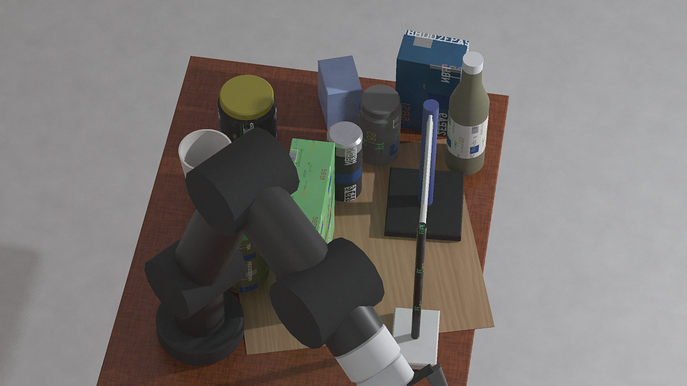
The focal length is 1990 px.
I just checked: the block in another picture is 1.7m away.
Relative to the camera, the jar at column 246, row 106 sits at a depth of 3m.
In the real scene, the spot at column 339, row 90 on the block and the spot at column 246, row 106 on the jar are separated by 0.15m, point to point.
